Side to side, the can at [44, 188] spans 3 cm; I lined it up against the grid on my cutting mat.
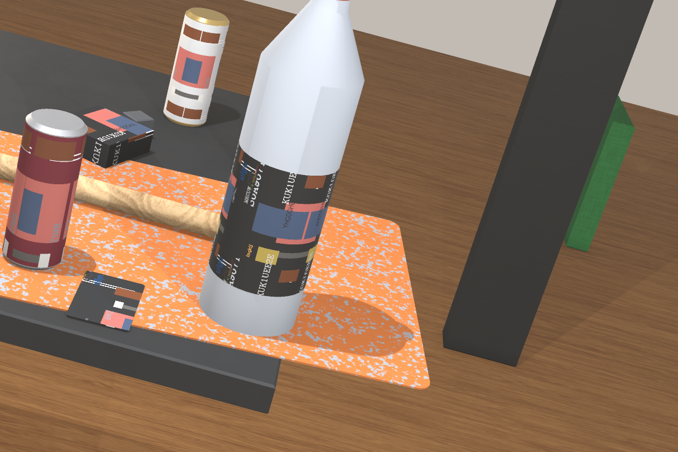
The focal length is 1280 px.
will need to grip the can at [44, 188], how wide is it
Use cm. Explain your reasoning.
Real size = 3.0 cm, as given
No estimate is needed, so the answer is 3.0 cm.
